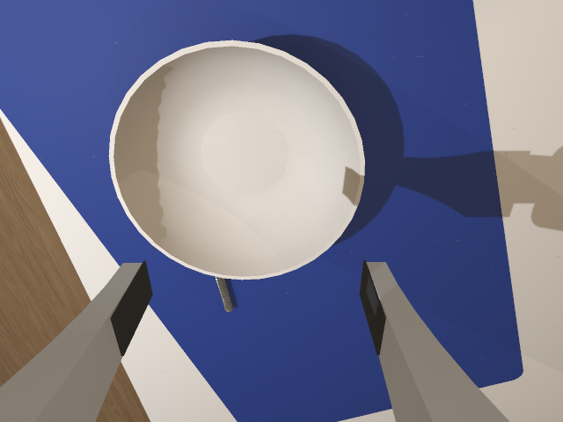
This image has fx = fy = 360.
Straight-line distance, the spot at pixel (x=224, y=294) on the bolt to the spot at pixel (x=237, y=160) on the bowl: 13.2 cm.
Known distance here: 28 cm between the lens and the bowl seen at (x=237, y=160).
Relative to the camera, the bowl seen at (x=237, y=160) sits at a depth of 28 cm.
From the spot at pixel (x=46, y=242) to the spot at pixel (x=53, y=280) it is 14.3 cm.
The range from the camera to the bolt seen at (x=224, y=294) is 33.6 cm.
